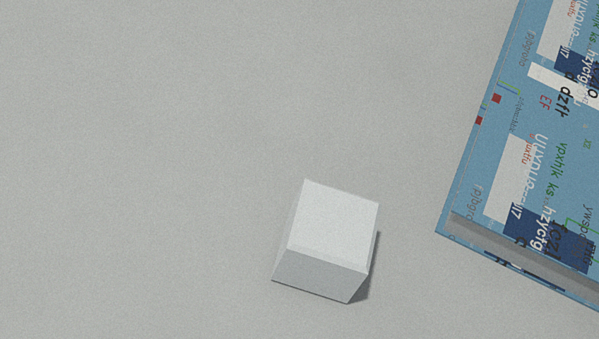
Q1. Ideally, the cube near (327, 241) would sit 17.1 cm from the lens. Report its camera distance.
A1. Around 22 cm

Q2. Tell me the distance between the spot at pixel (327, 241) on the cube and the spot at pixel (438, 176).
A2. Around 6.2 cm

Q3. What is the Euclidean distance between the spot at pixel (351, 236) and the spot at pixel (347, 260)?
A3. Around 0.7 cm

